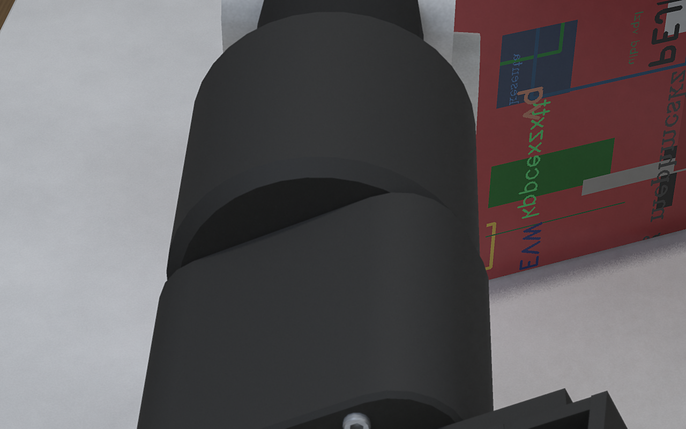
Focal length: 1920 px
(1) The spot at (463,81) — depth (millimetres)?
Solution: About 586mm
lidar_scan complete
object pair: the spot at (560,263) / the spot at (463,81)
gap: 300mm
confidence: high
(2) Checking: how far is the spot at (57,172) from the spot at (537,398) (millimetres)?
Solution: About 612mm
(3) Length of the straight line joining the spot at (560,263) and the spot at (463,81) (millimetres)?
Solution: 300mm
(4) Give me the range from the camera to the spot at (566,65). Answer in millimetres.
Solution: About 810mm
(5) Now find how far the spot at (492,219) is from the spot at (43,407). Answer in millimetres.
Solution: About 212mm
